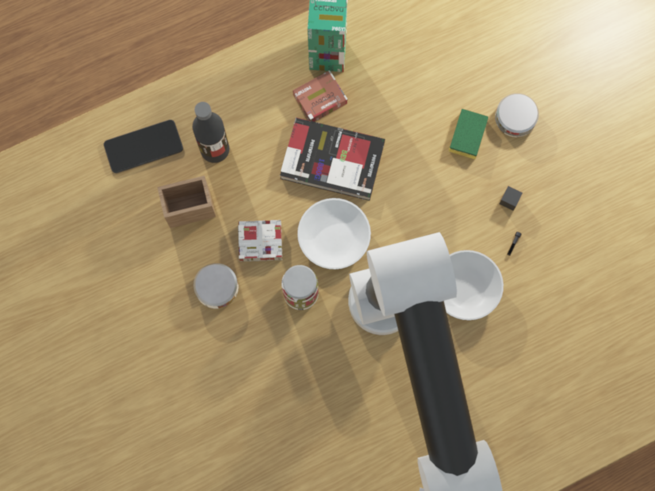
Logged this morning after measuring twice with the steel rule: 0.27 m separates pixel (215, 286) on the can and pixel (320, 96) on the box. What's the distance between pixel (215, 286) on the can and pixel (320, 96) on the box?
0.27 m
